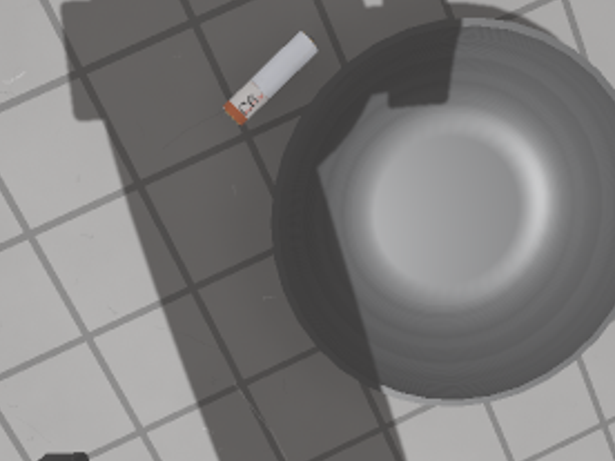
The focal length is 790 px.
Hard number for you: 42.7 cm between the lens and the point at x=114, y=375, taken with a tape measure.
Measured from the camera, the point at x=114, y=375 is 42.7 cm away.
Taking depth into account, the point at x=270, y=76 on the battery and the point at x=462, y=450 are 23.9 cm apart.
